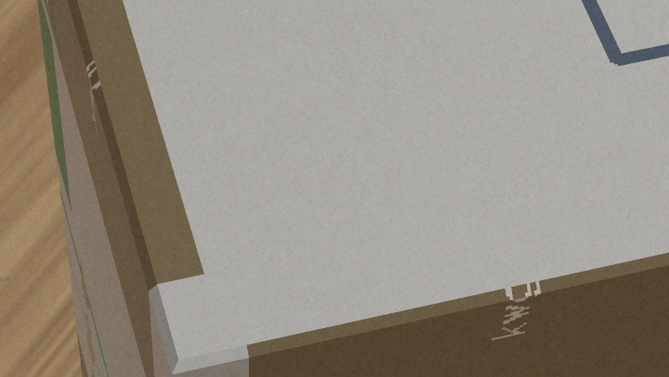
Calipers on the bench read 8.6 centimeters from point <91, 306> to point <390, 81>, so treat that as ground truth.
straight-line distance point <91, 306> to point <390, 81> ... 8.6 centimeters
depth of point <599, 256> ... 22.1 centimeters
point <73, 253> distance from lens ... 31.9 centimeters
